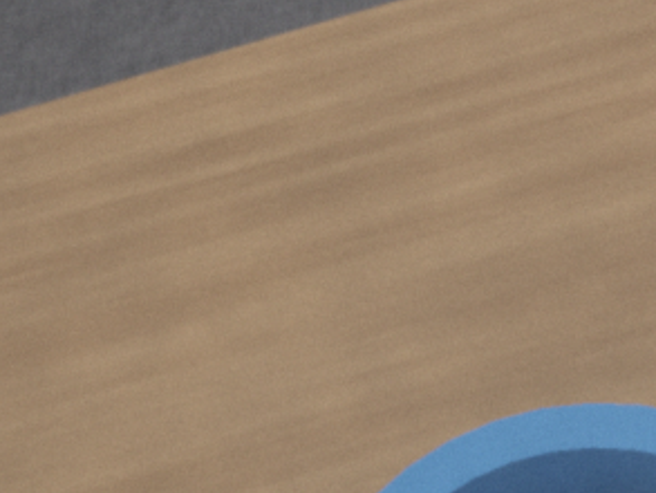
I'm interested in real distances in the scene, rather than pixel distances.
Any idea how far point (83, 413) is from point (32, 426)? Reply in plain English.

Roughly 0.4 in in a straight line.

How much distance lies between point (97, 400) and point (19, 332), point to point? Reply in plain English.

roughly 1.2 in

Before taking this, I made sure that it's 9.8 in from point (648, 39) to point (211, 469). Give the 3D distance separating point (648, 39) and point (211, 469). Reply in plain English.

9.8 in

